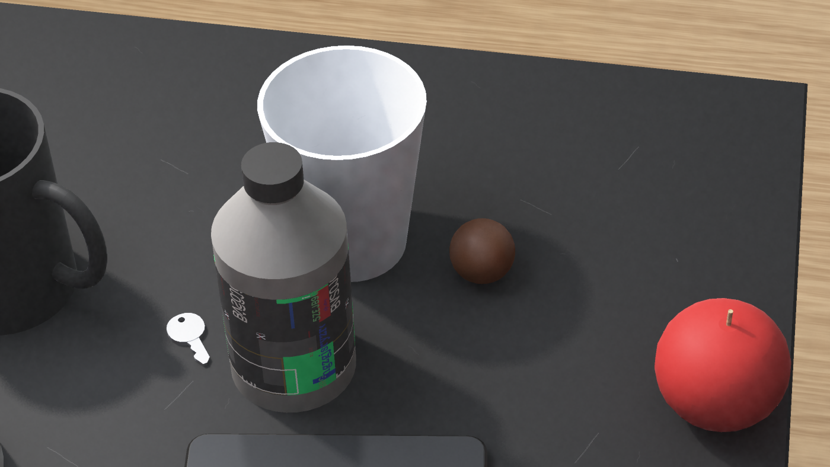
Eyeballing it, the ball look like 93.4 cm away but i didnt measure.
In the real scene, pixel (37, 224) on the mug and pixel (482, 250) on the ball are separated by 24.4 cm, point to point.
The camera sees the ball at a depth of 102.9 cm.
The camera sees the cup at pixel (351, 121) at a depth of 106.1 cm.
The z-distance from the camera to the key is 103 cm.
